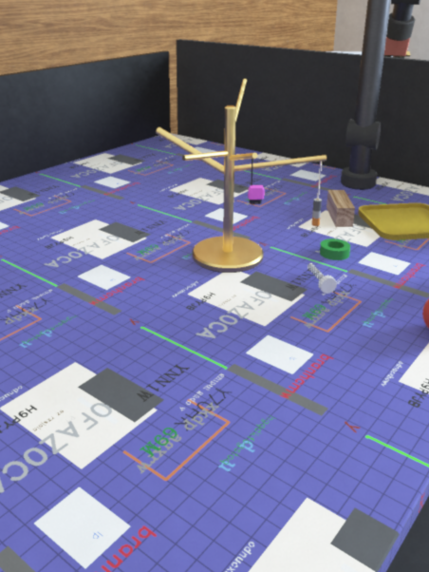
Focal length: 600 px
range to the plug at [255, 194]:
37.8 inches
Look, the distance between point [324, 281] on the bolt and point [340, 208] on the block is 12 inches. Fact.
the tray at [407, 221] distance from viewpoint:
51.9 inches
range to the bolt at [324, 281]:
40.6 inches
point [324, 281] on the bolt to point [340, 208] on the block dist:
12 inches
